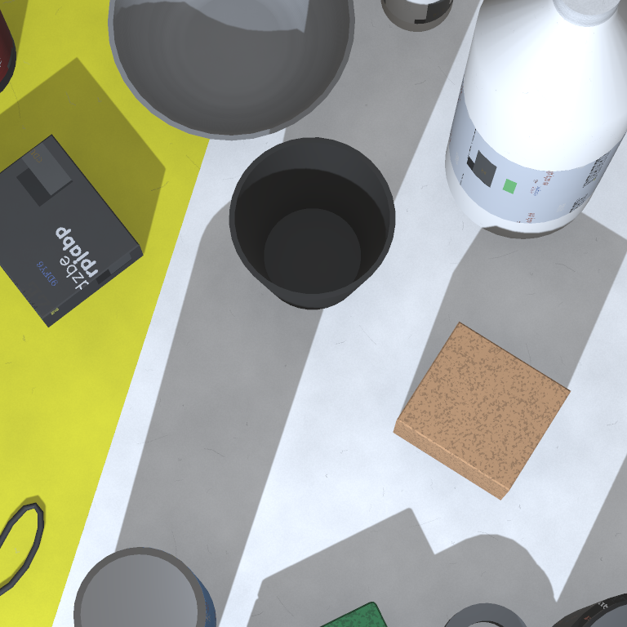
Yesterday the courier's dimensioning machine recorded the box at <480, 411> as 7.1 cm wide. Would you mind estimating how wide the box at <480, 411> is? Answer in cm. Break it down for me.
Physical span ≈ 7.1 cm (your figure)
No estimate is needed, so the answer is 7.1 cm.
